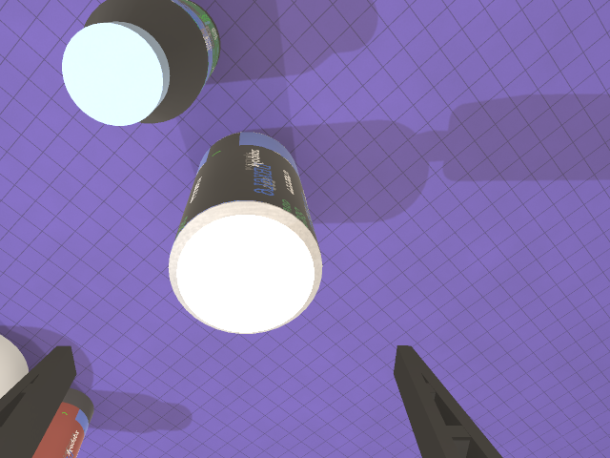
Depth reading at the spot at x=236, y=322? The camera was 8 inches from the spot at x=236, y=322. You said it's 8 inches.
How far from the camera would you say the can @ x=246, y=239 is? 7.3 inches from the camera.
